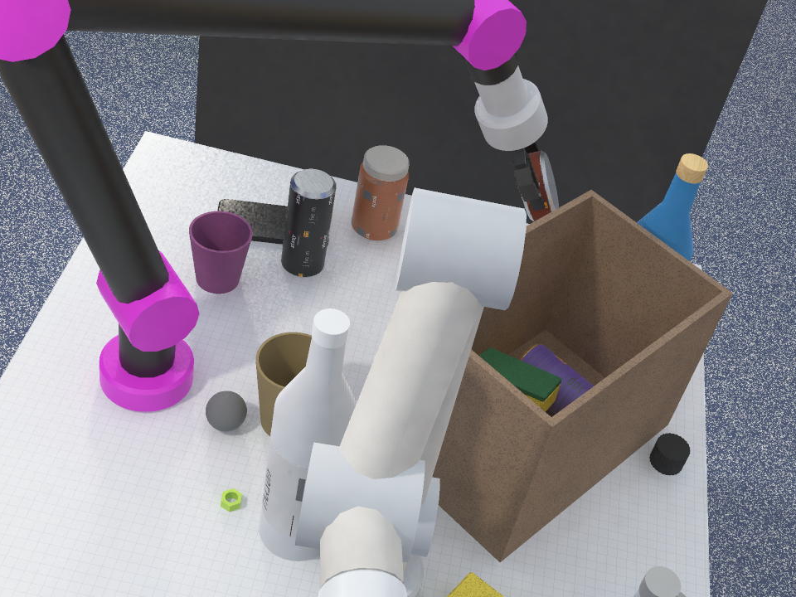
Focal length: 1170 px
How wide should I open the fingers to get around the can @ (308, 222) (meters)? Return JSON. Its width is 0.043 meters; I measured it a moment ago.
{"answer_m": 0.043}
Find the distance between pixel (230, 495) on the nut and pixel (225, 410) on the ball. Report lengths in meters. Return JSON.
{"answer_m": 0.077}
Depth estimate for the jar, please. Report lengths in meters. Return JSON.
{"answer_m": 1.24}
